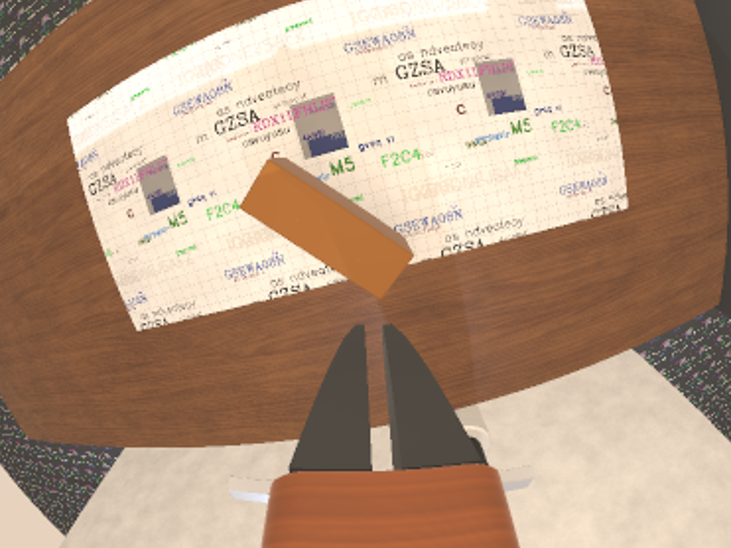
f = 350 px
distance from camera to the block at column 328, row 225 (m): 0.265
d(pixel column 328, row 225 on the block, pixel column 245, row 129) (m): 0.138
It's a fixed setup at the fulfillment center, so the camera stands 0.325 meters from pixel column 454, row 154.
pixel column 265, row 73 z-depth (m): 0.296
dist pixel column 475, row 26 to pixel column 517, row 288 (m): 0.285
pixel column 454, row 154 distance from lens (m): 0.325
